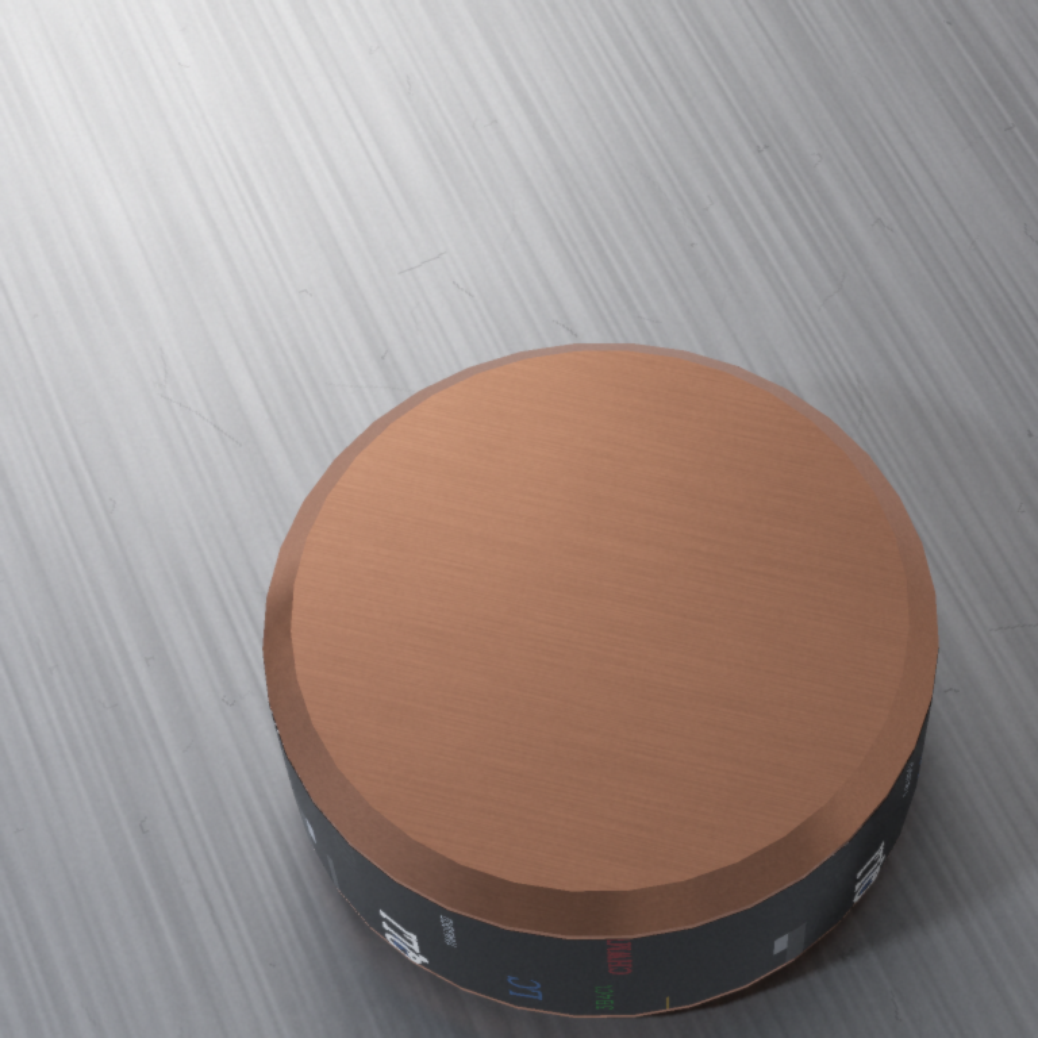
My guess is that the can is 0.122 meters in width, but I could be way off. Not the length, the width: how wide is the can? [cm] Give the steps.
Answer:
Distance from the camera ≈ 34.0 cm
Edges: (264, 633), (925, 724)
Size in pixels = sqrt((925 - 264)^2 + (724 - 633)^2) = 667 px
Focal length ≈ 2740 px
Actual size = distance from the camera * size in pixels / focal length = 34.0 * 667 / 2740 = 8.3 cm
